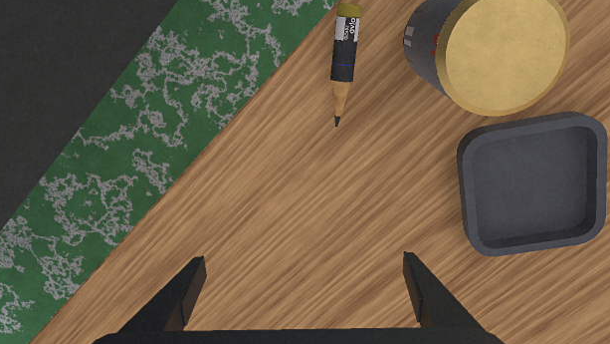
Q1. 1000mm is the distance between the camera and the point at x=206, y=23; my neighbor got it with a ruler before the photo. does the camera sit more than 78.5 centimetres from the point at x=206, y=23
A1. Yep.

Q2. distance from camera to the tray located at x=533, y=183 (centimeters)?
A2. 32.8 centimetres.

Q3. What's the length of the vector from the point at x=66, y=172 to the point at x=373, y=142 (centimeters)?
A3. 106.2 centimetres.

